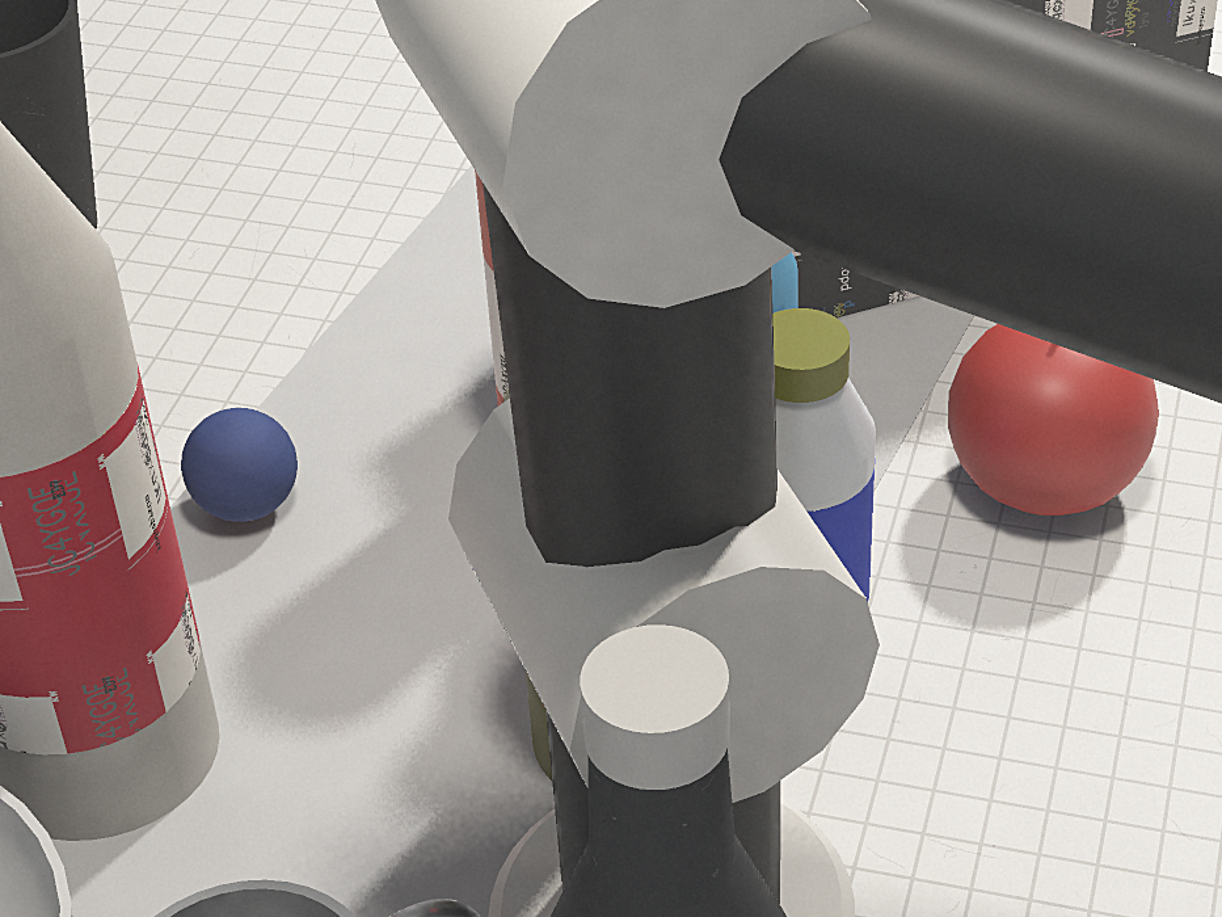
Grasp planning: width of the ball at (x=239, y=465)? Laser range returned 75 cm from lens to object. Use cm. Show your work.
Depth = 75.0 cm (your figure)
Endpoints: (198, 424), (279, 504)
Size in the image = √((279 − 198)² + (504 − 424)²) = 114 px
Focal length ≈ 2450 px
Real size = depth × size in the image ÷ focal length = 75.0 × 114 ÷ 2450 = 3.5 cm
